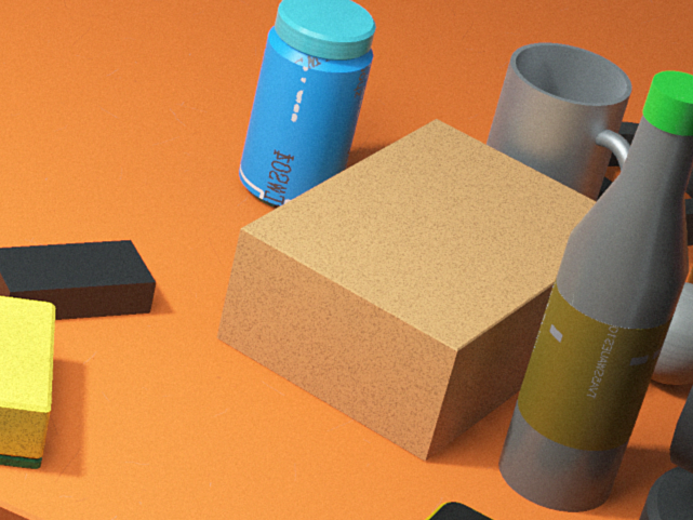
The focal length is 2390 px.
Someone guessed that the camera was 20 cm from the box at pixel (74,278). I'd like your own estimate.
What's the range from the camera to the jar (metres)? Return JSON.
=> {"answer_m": 1.347}
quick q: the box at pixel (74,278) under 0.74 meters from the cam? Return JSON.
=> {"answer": false}
